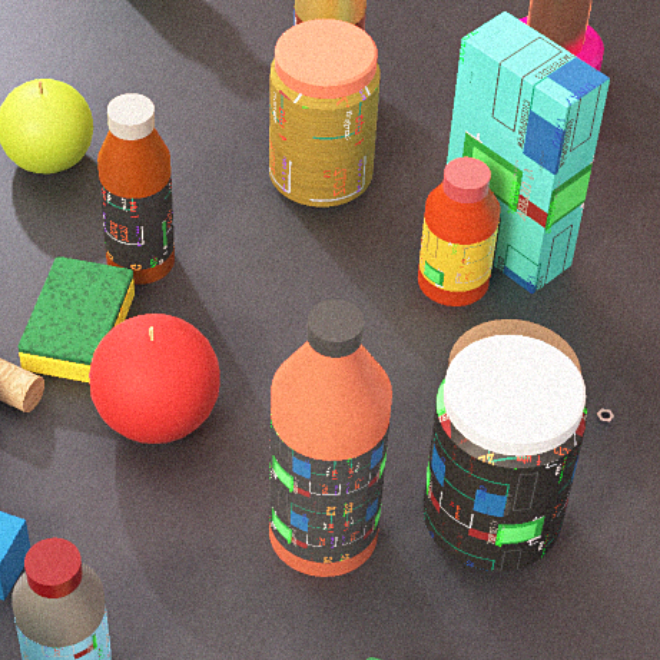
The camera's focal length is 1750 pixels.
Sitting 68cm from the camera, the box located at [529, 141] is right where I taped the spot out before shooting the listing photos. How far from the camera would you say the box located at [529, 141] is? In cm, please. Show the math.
Depth = 68.0 cm (given)
No estimate is needed, so the answer is 68.0 cm.
